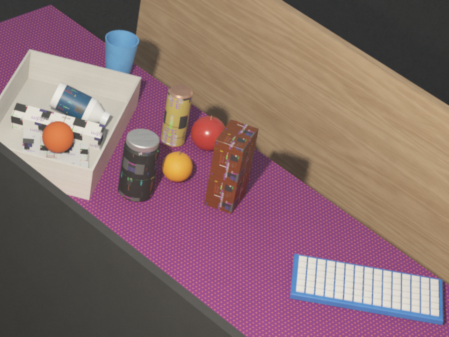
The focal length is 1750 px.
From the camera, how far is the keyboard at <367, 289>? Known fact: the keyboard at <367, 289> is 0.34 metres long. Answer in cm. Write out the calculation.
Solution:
Actual size ≈ 34.0 cm (given)
Opposite edges: (292, 276), (442, 302)
Size in pixels = √((442 - 292)² + (302 - 276)²) = 152 px
Distance = focal length · actual size / size in pixels = 1750 · 34.0 / 152 = 391.4 cm
